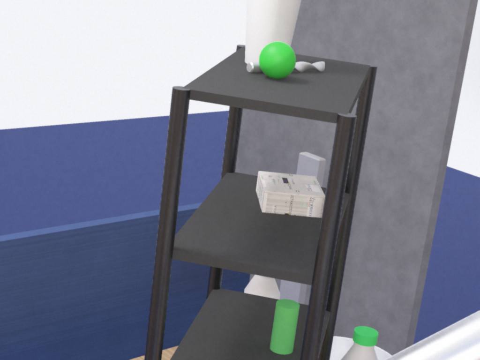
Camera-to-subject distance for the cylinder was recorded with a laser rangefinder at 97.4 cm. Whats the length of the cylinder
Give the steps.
Distance = 97.4 cm (given)
Edges: (280, 354), (288, 299)
Span in the image = √((288 − 280)² + (354 − 299)²) = 56 px
Focal length ≈ 980 px
True span = distance × span in the image ÷ focal length = 97.4 × 56 ÷ 980 = 5.6 cm
